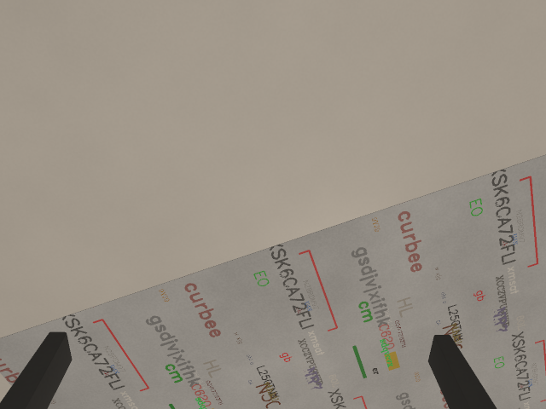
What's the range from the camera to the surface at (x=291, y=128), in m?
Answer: 0.154 m
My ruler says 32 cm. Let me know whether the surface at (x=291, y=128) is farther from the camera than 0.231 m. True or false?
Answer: true
